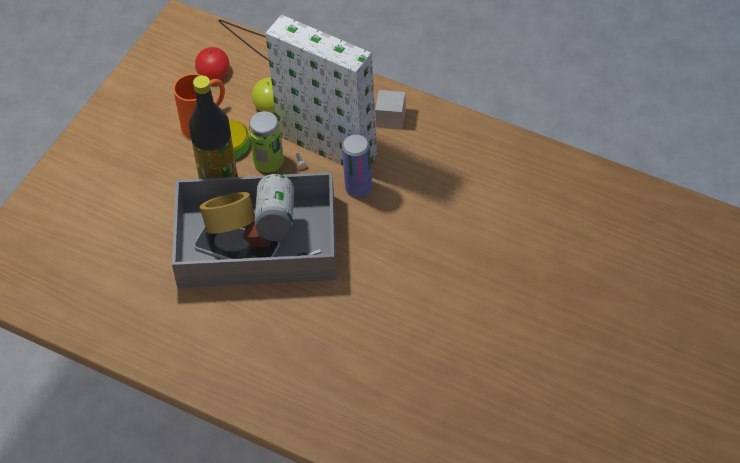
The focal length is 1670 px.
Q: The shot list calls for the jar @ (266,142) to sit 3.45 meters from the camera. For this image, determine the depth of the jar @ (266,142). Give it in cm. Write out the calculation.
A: Actual size ≈ 5.8 cm
Endpoints: (251, 144), (281, 139)
Size in pixels = sqrt((281 - 251)^2 + (144 - 139)^2) = 30 px
Distance from the camera = focal length * actual size / size in pixels = 1670 * 5.8 / 30 = 322.9 cm
